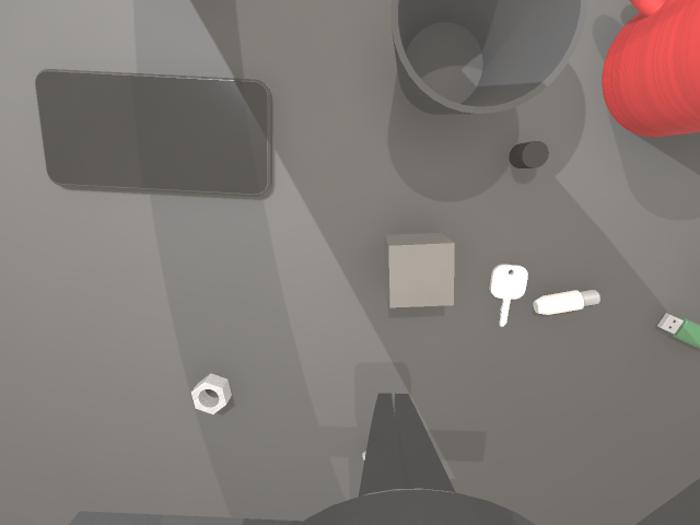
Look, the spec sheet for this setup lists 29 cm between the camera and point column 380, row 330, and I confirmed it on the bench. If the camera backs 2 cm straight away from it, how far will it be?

31 cm

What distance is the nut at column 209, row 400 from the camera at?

roughly 30.1 cm

